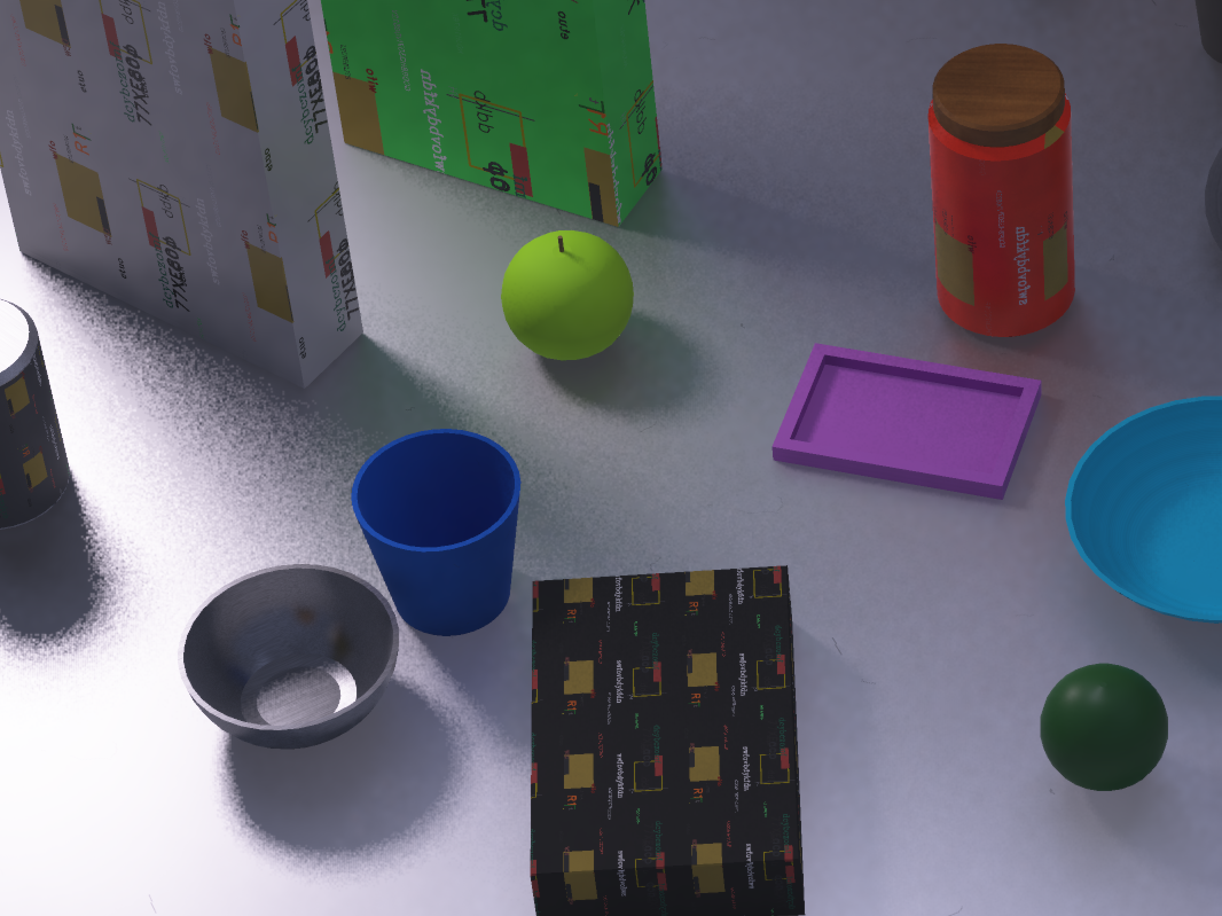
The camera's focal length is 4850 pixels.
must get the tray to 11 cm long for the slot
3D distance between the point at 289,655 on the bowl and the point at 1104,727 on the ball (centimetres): 43
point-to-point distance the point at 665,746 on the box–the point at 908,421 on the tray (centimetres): 29
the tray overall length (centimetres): 13
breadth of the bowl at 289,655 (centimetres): 11
